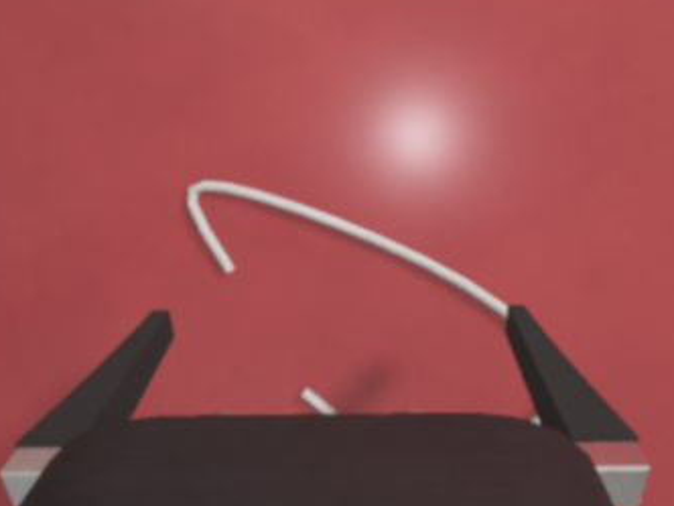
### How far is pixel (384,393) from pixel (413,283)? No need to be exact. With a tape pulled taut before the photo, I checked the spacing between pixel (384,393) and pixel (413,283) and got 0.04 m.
0.04 m

